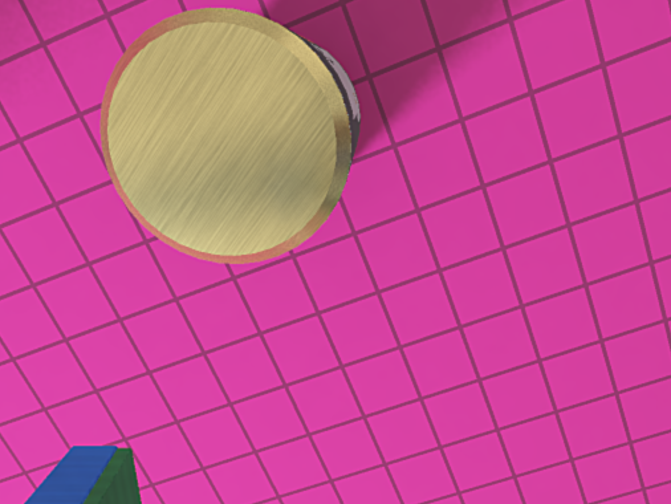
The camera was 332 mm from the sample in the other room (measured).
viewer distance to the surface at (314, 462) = 326 mm
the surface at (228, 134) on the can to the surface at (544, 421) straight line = 241 mm
